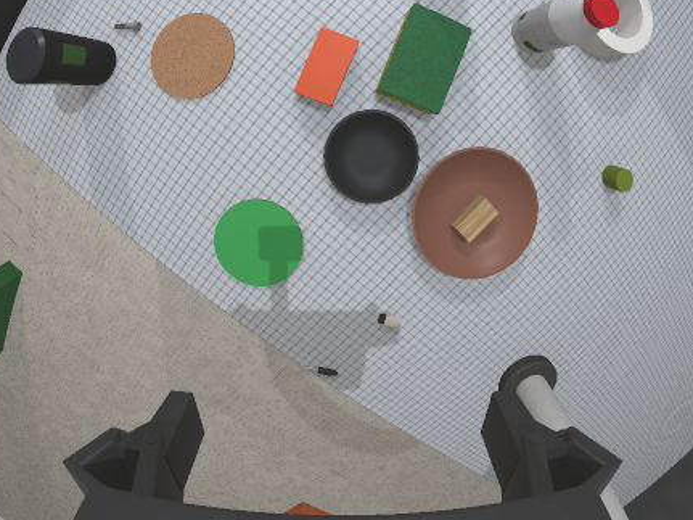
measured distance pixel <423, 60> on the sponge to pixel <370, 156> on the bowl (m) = 0.115
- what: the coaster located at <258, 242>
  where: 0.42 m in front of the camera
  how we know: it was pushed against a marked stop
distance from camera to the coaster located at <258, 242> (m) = 0.42
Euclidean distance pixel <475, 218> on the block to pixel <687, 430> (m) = 0.835
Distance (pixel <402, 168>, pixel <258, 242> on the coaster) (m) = 0.175
